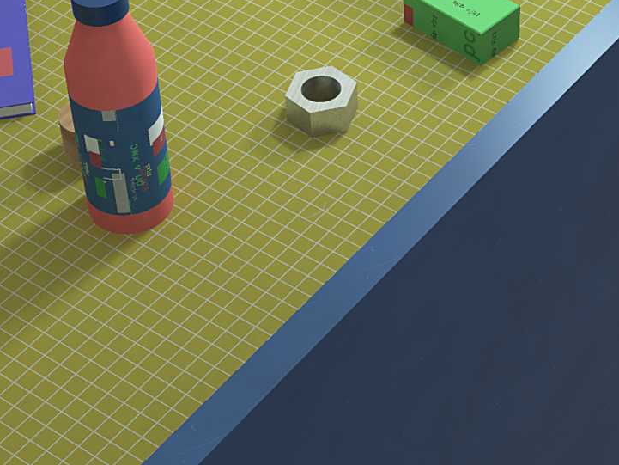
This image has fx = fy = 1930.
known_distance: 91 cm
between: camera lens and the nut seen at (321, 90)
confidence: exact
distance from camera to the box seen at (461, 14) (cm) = 93
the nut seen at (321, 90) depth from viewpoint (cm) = 91
